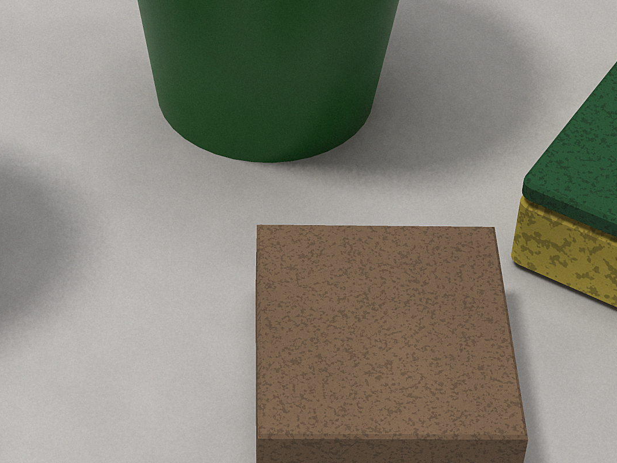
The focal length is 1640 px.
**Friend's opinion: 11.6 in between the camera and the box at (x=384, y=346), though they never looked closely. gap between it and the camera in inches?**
around 15.1 in

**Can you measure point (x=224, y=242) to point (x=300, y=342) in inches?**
around 2.6 in

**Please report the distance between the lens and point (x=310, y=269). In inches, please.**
around 15.7 in

